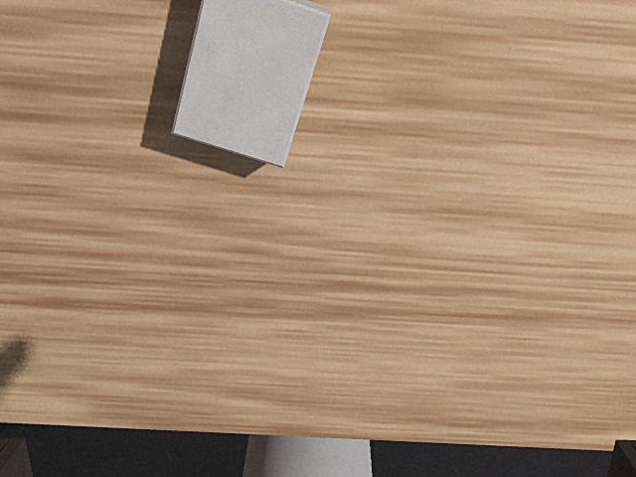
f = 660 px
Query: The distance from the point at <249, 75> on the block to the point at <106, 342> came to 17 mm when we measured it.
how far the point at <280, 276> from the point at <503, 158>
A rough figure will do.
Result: 12 centimetres
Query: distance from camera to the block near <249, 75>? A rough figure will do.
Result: 27 centimetres
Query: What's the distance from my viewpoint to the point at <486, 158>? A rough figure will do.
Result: 31 centimetres
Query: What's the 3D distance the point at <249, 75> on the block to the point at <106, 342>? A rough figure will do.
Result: That 17 mm doesn't fit this picture. I'd estimate 17 centimetres.
